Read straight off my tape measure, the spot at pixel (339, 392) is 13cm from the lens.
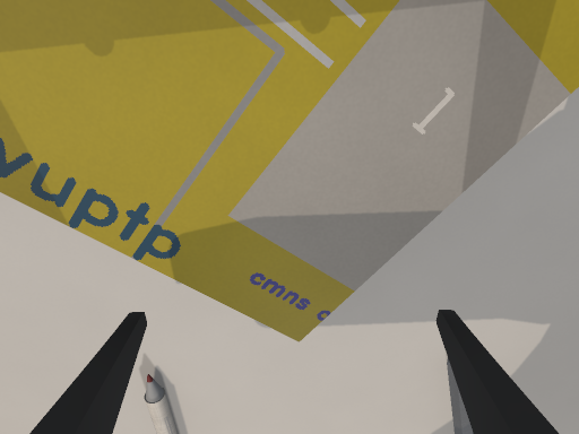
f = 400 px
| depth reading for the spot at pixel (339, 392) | 13cm. |
